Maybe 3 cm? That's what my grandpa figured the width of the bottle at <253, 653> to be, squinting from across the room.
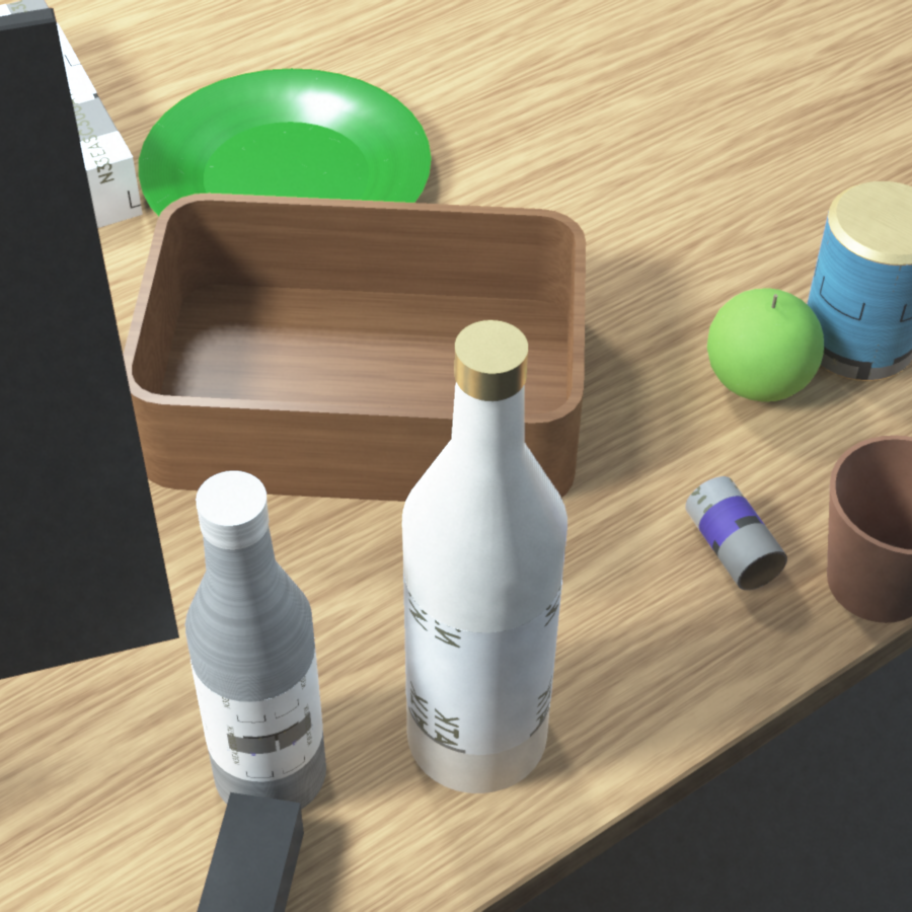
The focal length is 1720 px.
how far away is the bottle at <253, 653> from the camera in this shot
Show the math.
Actual size ≈ 5.8 cm
Endpoints: (189, 647), (313, 635)
Size in pixels = √((313 - 189)² + (647 - 635)²) = 125 px
Distance = focal length · actual size / size in pixels = 1720 · 5.8 / 125 = 79.8 cm
